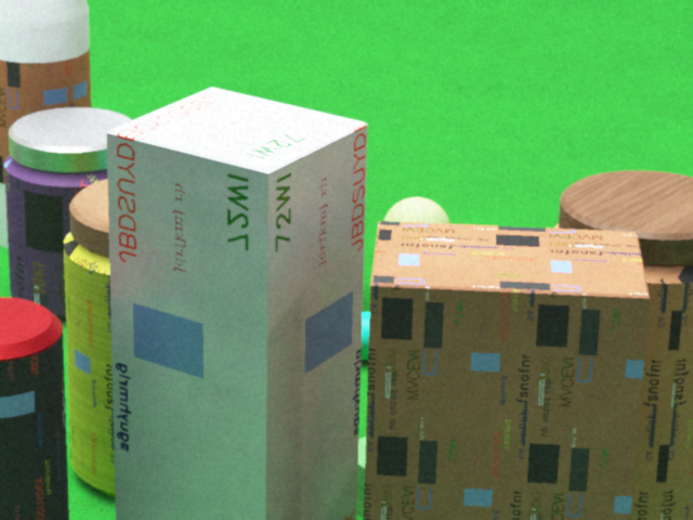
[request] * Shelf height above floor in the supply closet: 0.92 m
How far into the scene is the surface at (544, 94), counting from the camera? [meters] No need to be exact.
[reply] roughly 1.48 m
